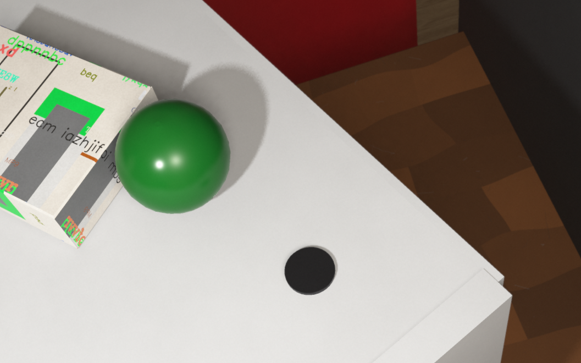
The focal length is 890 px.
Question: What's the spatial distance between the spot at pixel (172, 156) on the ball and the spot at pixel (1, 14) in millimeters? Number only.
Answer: 168

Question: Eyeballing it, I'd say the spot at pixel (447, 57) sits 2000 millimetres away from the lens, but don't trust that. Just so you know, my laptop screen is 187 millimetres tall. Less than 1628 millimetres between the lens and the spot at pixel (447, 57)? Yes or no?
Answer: Yes

